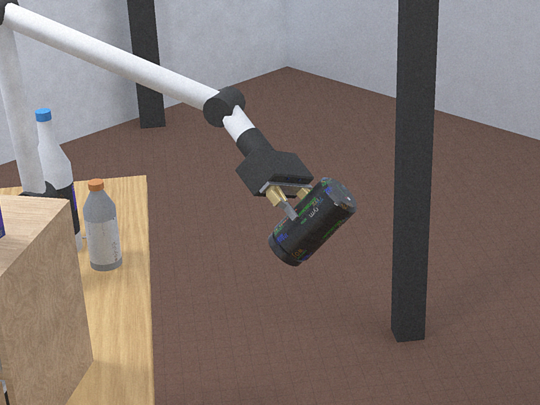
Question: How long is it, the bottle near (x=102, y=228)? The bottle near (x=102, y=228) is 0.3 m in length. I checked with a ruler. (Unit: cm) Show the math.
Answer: Actual size = 30.0 cm (from the question)
There's nothing to calculate: the length is 30.0 cm.
